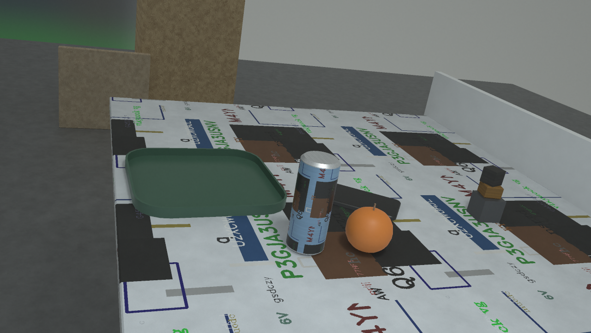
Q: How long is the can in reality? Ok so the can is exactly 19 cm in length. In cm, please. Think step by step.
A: True size = 19.0 cm (given)
No estimate is needed, so the answer is 19.0 cm.
